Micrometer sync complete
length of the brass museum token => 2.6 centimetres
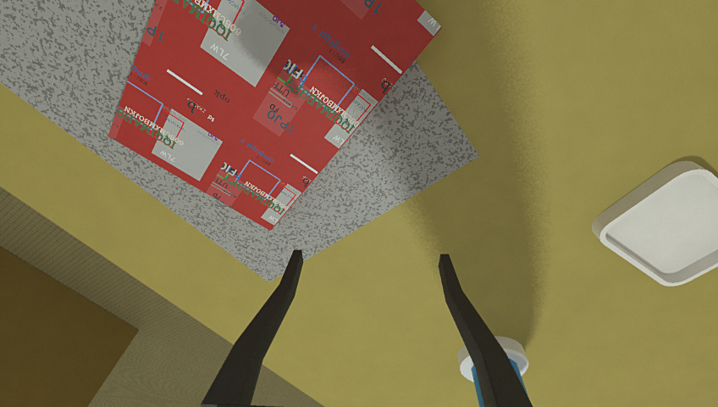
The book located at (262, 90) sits 25.1 centimetres from the camera.
